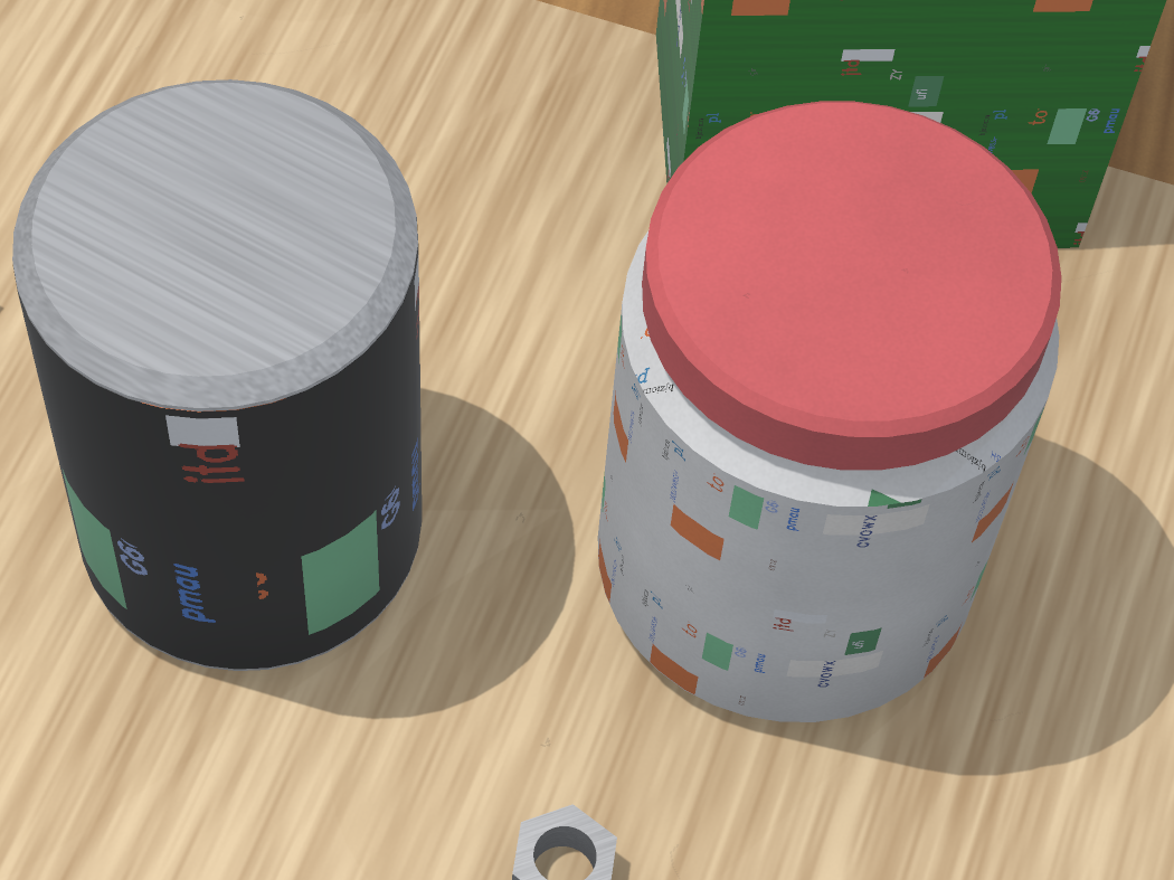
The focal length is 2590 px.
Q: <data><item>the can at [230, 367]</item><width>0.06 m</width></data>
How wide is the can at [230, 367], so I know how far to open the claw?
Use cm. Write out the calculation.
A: True size ≈ 6.0 cm (given)
There's nothing to calculate: the width is 6.0 cm.
